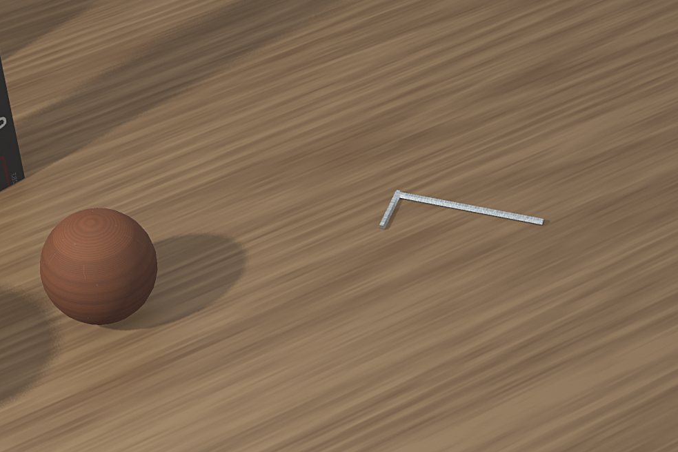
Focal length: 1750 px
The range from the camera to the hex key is 91 cm.
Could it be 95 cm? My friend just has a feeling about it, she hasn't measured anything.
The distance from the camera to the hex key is 91 cm.
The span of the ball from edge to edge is 6 cm.
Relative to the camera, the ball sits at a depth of 82 cm.
